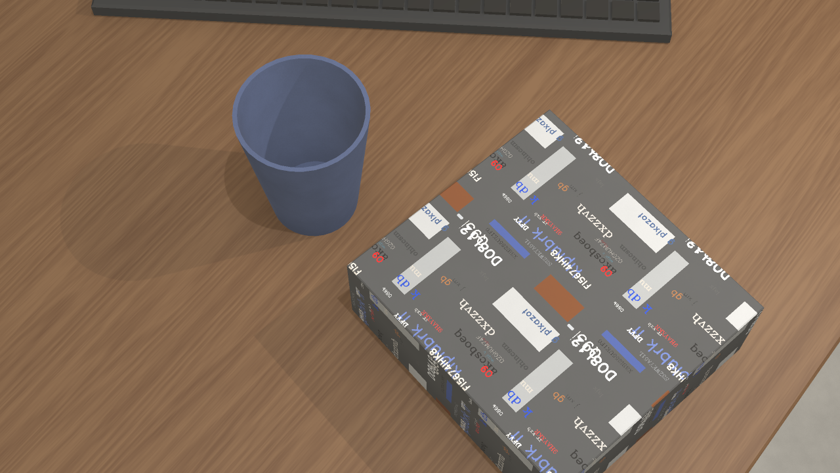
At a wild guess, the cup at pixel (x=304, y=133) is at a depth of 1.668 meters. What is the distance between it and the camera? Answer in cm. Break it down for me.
True span ≈ 8.1 cm
Edges: (254, 170), (370, 112)
Apparent span = √((370 - 254)² + (170 - 112)²) = 130 px
Focal length ≈ 1270 px
Depth = focal length · true span / apparent span = 1270 · 8.1 / 130 = 79.1 cm
